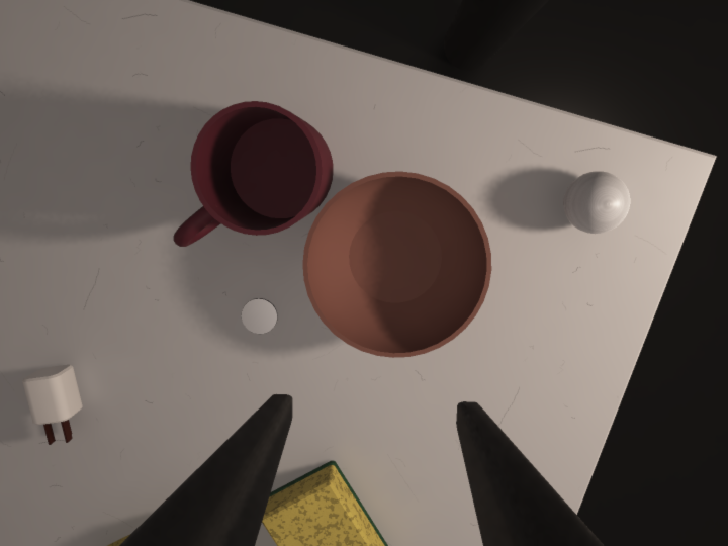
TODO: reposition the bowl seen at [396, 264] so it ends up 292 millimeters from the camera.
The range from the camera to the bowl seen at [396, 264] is 399 millimeters.
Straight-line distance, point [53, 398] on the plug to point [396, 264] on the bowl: 254 millimeters.
